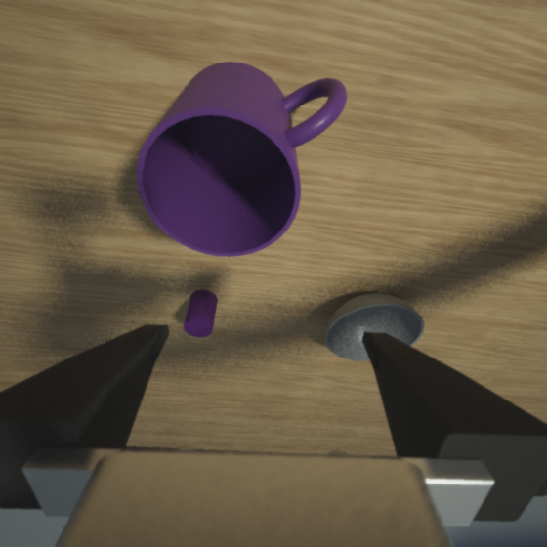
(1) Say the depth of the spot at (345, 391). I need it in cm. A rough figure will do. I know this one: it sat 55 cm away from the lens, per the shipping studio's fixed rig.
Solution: 55
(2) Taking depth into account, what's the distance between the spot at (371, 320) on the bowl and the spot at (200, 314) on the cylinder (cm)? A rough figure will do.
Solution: 22
